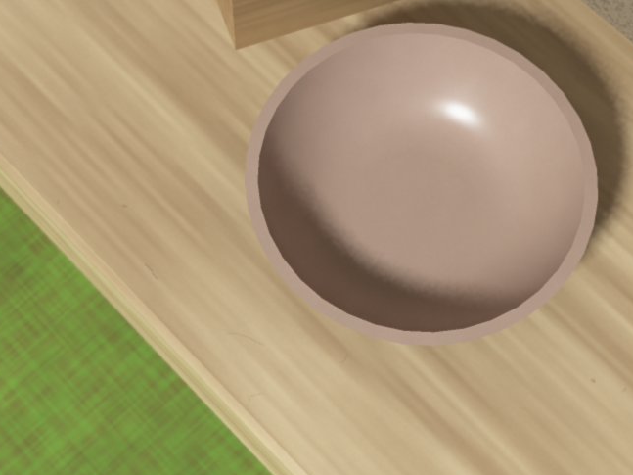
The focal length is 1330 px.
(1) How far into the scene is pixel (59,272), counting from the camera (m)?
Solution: I'd say 1.013 m.
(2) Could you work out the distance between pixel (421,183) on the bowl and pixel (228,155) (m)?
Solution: I get 0.048 m.
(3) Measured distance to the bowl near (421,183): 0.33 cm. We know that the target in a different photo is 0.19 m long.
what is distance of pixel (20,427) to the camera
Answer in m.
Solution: Maybe 0.968 m.
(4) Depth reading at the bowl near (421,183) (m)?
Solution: Roughly 0.325 m. The 0.33 cm figure must have the wrong number or unit.
